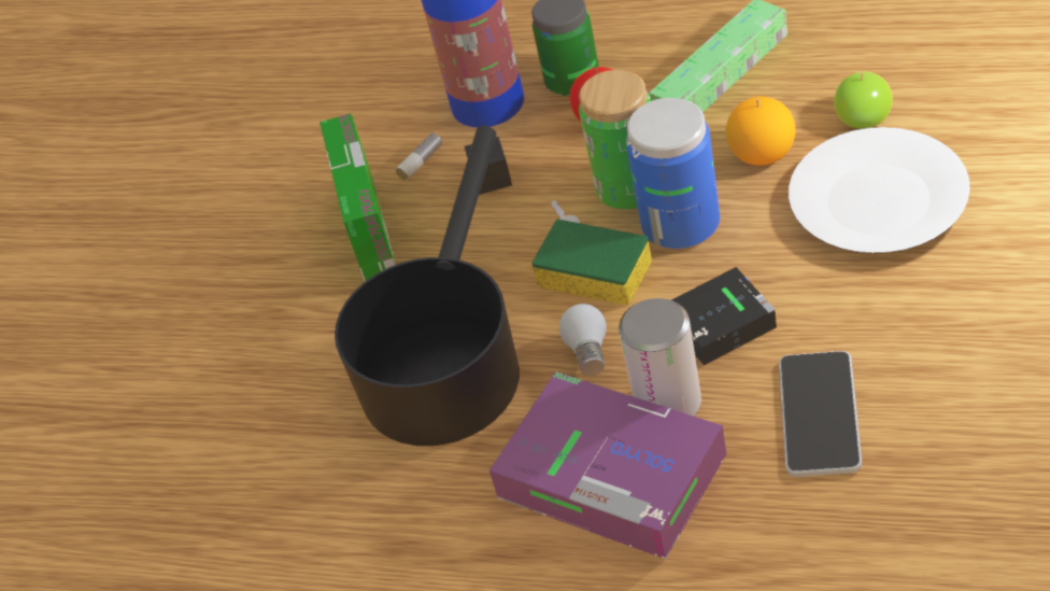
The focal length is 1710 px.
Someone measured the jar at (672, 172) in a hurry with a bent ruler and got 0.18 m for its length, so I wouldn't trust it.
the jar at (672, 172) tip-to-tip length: 0.16 m
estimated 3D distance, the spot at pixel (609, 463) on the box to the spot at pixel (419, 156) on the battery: 0.53 m
